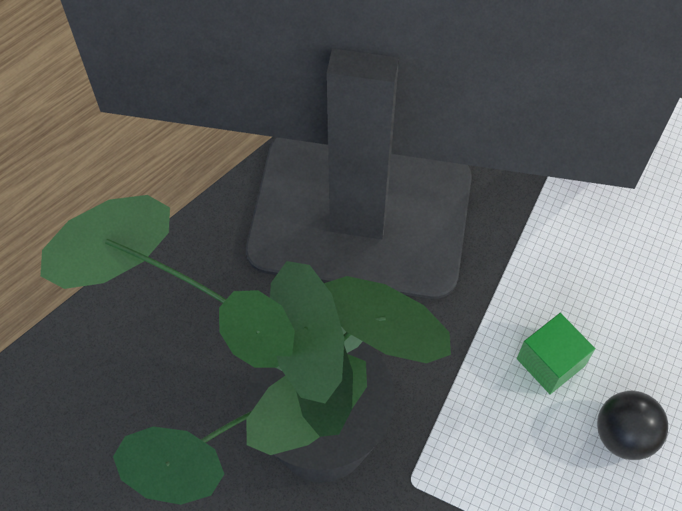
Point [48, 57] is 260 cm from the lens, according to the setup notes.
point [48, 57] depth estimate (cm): 260
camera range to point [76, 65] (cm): 258.9
